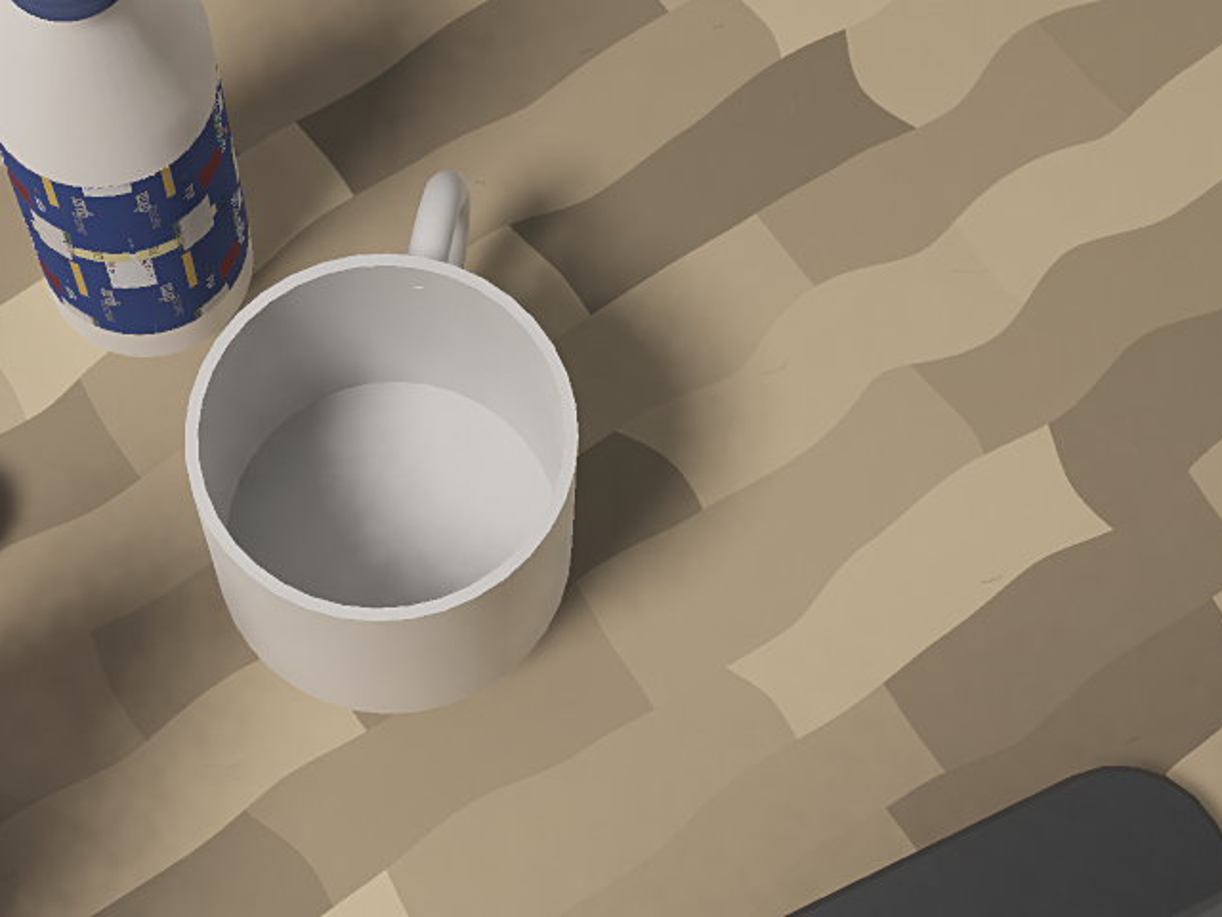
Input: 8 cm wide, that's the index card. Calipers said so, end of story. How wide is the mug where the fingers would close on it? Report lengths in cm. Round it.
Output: 9
